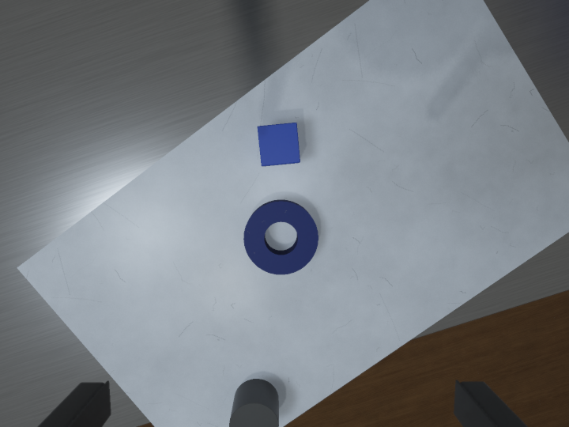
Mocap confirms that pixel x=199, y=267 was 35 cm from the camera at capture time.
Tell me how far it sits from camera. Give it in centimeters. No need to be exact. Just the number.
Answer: 35
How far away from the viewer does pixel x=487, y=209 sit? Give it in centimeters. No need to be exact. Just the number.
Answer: 35
